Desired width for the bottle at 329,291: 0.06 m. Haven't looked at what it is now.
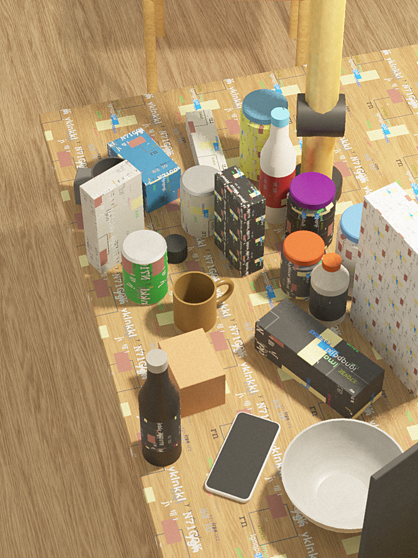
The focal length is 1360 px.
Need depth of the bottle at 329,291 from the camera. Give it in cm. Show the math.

Real size ≈ 5.9 cm
Endpoints: (310, 287), (347, 291)
Size in pixels = sqrt((347 - 310)^2 + (291 - 287)^2) = 37 px
Distance from the camera = focal length * real size / size in pixels = 1360 * 5.9 / 37 = 216.9 cm
